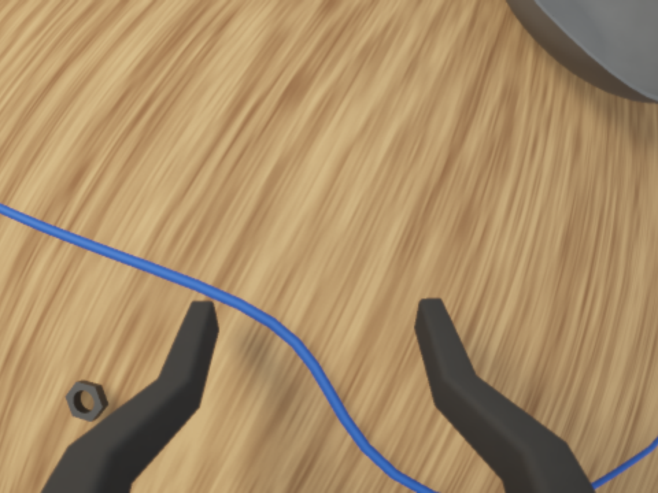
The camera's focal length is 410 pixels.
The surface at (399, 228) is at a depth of 6 inches.
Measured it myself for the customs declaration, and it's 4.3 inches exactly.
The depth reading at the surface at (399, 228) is 4.3 inches.
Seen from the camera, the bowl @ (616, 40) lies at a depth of 5.7 inches.
